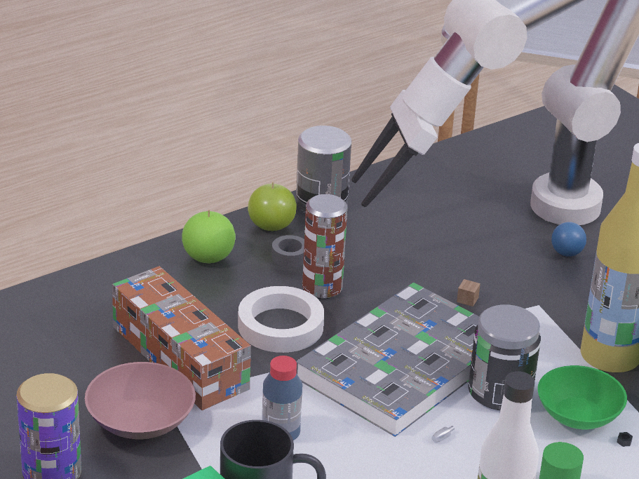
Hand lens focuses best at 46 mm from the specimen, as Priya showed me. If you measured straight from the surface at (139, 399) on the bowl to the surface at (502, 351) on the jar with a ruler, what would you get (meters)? 0.43 meters.
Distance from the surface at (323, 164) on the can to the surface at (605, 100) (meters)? 0.39 meters.
